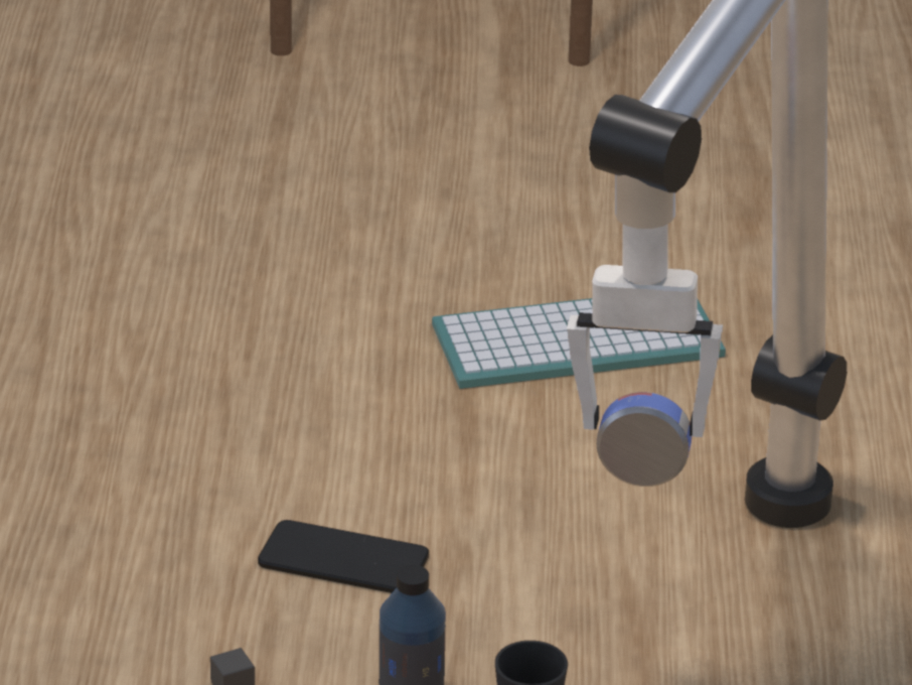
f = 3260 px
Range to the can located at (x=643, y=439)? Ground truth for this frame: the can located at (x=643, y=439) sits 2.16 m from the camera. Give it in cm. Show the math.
Depth ≈ 216.0 cm (given)
No estimate is needed, so the answer is 216.0 cm.
